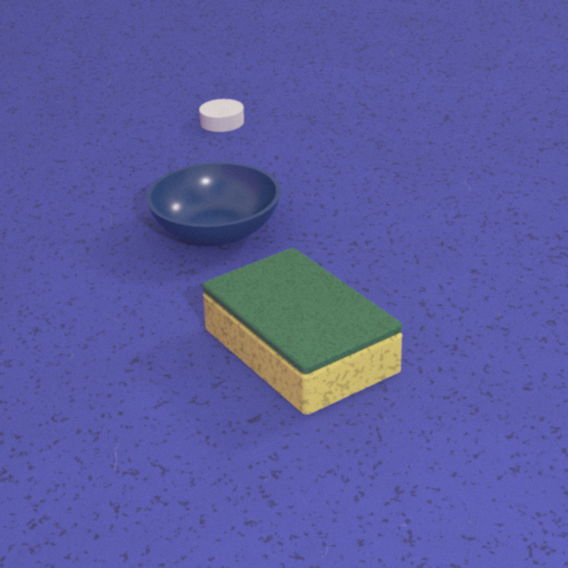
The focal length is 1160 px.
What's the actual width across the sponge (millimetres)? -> 73
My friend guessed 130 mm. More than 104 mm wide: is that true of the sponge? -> No.
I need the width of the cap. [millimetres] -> 34
